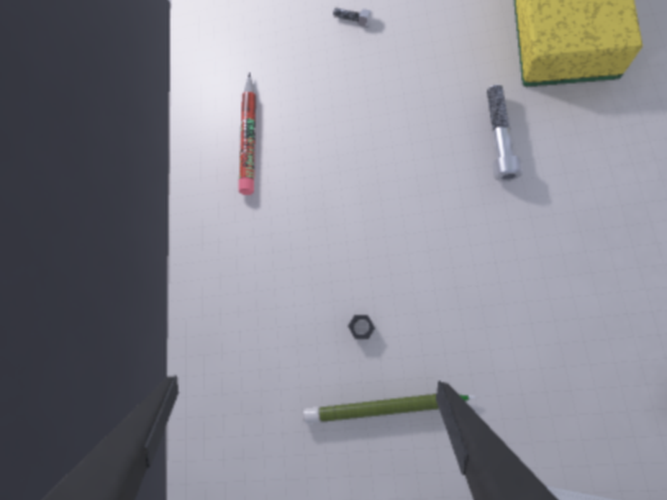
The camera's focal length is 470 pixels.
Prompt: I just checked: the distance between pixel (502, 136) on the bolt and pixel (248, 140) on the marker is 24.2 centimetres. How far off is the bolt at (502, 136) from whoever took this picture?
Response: 43 centimetres.

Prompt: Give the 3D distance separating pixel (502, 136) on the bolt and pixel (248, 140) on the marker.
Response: 24.2 centimetres.

